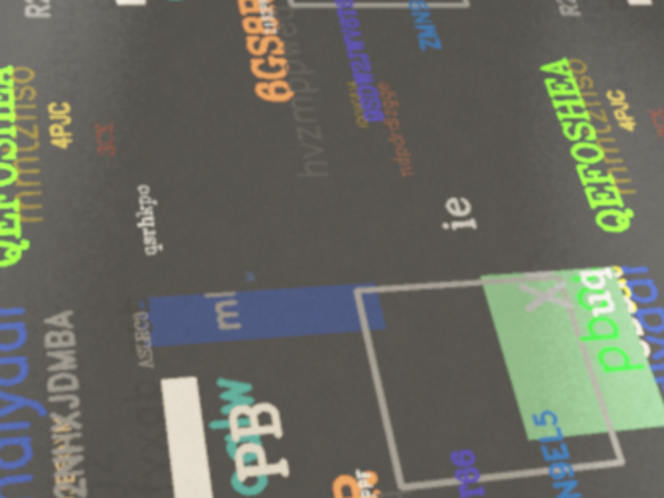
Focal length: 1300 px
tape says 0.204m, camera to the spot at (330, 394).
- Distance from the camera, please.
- 0.204m
